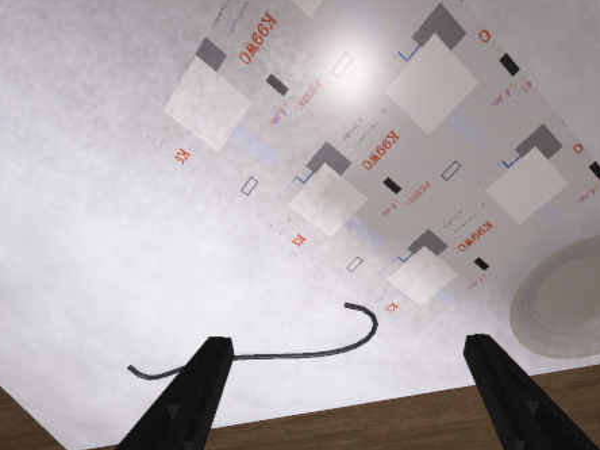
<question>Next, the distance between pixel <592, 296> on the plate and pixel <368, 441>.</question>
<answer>About 161 centimetres</answer>
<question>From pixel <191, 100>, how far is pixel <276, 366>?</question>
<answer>About 27 centimetres</answer>
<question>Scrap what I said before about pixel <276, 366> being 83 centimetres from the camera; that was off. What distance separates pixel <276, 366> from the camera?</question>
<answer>About 39 centimetres</answer>
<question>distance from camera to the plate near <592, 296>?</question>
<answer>About 32 centimetres</answer>
